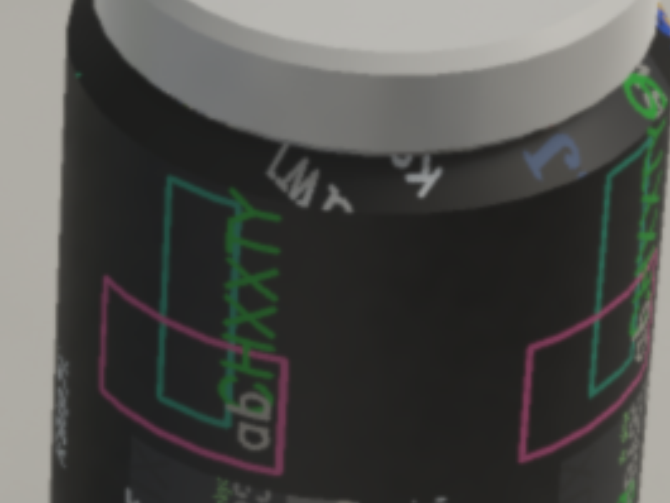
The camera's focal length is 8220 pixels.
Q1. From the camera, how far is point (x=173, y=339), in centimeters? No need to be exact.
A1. 101cm

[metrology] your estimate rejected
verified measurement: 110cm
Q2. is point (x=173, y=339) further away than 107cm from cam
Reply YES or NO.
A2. YES

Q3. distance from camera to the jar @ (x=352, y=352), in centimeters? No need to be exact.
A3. 109cm

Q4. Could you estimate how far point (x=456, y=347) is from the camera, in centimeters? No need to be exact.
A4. 109cm

